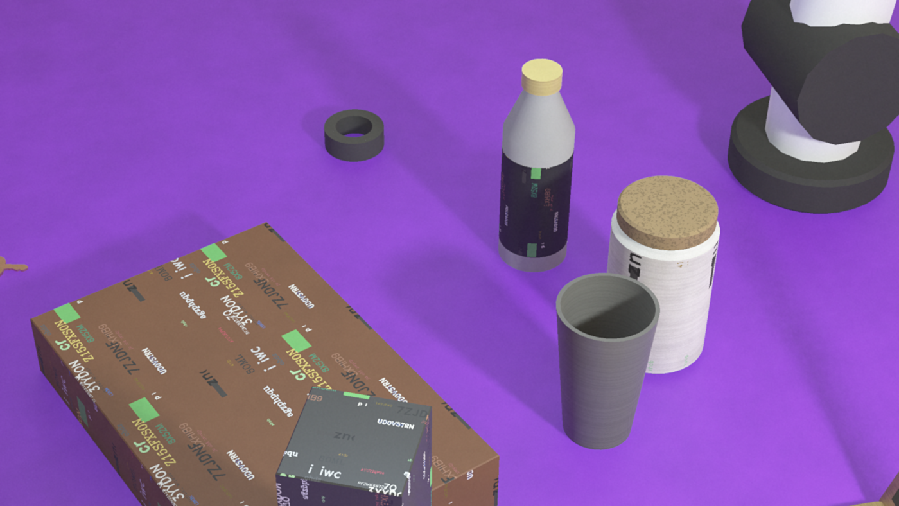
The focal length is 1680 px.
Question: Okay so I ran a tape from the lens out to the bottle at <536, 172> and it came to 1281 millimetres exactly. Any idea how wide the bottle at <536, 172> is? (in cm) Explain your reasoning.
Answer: Depth = 128.1 cm (from the question)
Endpoints: (501, 163), (572, 167)
Span in the image = √((572 - 501)² + (167 - 163)²) = 71 px
Physical span = depth · span in the image / focal length = 128.1 · 71 / 1680 = 5.4 cm
